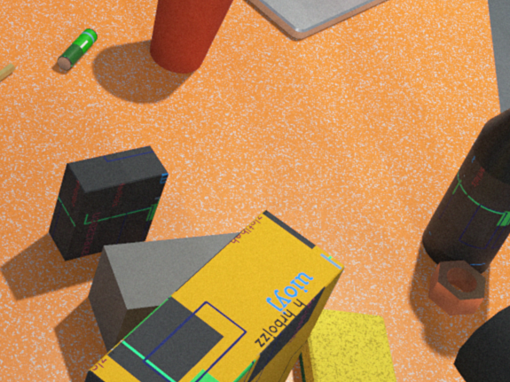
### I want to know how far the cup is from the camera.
109.8 cm

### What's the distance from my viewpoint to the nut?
104.5 cm

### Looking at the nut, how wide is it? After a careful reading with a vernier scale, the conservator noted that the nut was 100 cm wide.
Roughly 4.3 cm. The 100 cm figure must have the wrong number or unit.

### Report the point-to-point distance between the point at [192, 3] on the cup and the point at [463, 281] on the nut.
31.9 cm

